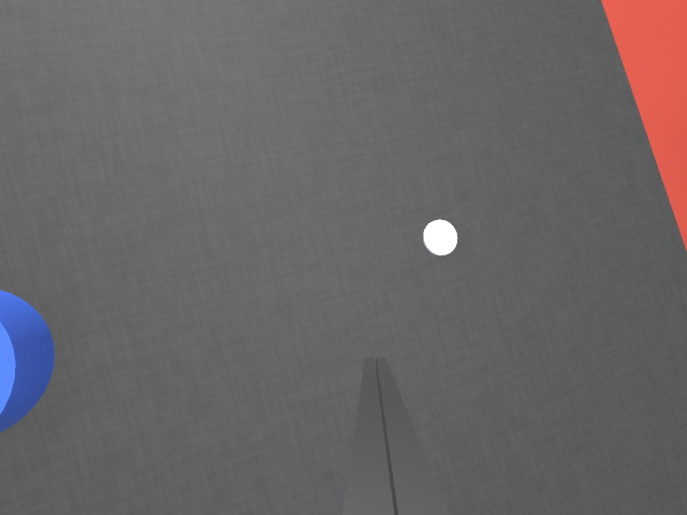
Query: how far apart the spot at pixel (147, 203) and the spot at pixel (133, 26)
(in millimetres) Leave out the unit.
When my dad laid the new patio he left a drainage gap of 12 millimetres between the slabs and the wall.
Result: 95
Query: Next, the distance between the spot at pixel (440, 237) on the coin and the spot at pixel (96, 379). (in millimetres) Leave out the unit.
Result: 189
